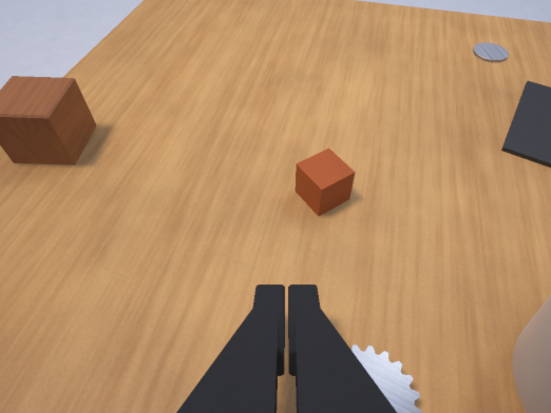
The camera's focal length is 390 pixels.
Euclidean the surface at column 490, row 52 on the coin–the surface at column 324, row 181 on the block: 6.8 in
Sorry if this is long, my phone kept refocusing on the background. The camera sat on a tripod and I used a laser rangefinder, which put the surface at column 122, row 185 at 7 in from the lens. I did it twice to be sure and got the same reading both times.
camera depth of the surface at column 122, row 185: 7 in
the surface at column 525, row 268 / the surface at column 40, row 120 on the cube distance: 8 in
